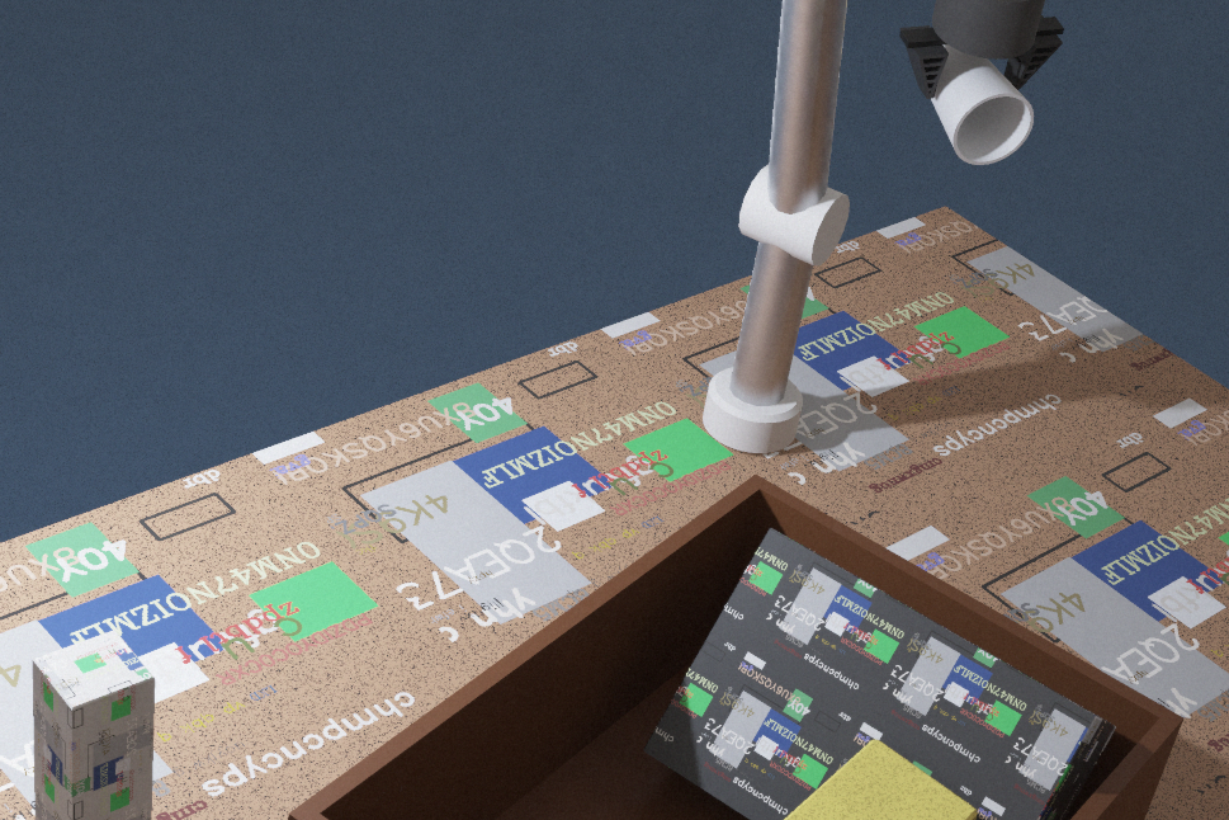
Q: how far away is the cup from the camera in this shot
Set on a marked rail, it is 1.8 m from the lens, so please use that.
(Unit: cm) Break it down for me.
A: Distance ≈ 180.0 cm (given)
No estimate is needed, so the answer is 180.0 cm.
